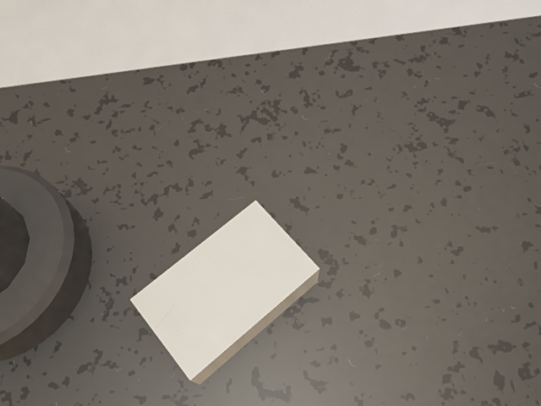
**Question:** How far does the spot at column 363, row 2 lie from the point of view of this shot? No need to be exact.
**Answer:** 1.2 meters

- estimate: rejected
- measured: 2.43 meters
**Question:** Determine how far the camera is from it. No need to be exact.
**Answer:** 2.43 meters

